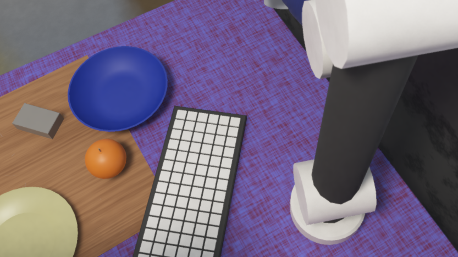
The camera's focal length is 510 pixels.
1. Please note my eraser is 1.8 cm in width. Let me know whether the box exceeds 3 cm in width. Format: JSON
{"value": true}
